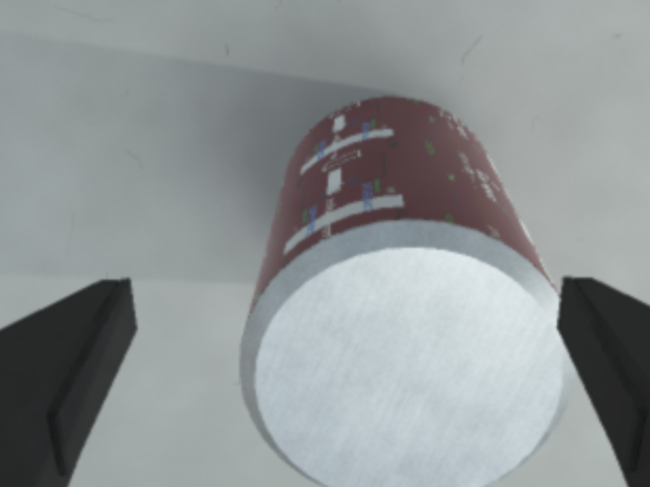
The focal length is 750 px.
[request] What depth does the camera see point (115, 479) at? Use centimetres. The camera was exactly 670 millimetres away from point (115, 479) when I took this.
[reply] 67 cm
